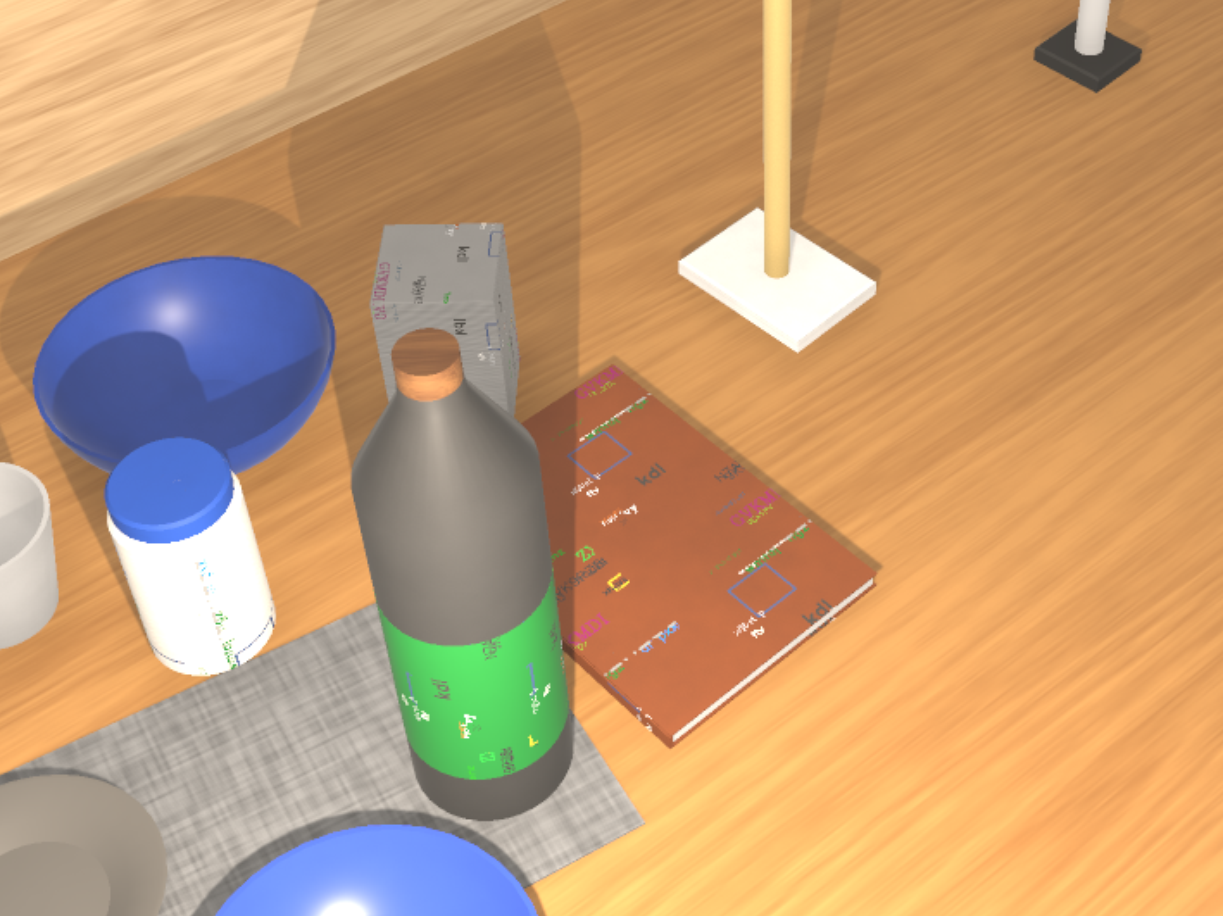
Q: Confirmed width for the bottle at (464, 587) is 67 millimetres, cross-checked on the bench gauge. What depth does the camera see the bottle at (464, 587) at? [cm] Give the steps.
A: True span ≈ 6.7 cm (from the question)
Edges: (374, 593), (549, 554)
Span in pixels = √((549 - 374)² + (593 - 554)²) = 179 px
Focal length ≈ 1980 px
Depth = focal length × true span / span in pixels = 1980 × 6.7 / 179 = 74.1 cm
